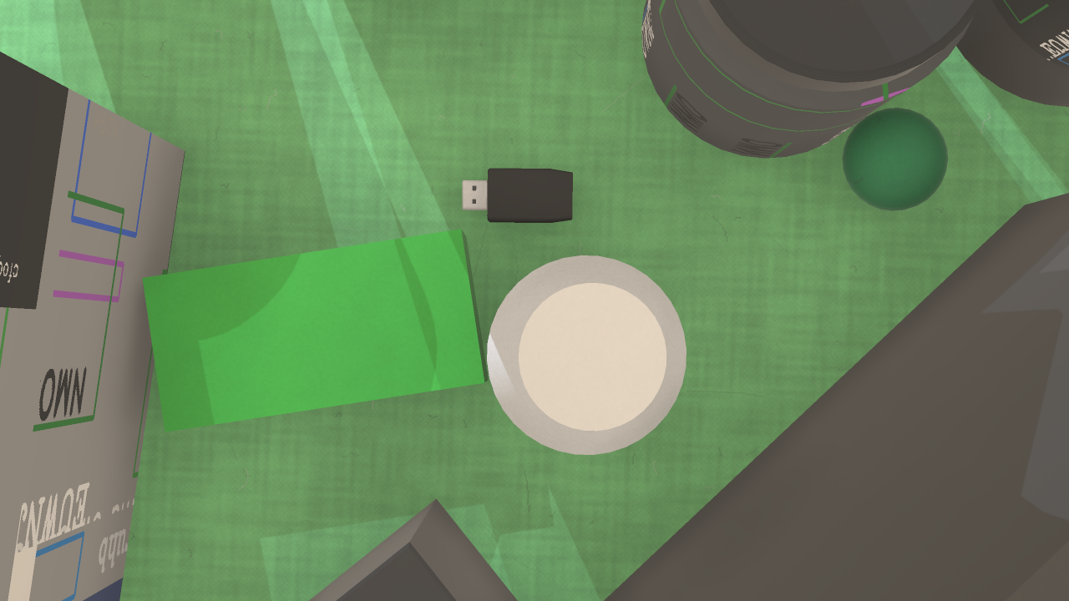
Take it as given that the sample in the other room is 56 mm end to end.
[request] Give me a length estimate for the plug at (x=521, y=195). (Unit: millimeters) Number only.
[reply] 30
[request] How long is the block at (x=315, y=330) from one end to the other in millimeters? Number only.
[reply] 84
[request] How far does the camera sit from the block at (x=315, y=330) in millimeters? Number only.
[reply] 382
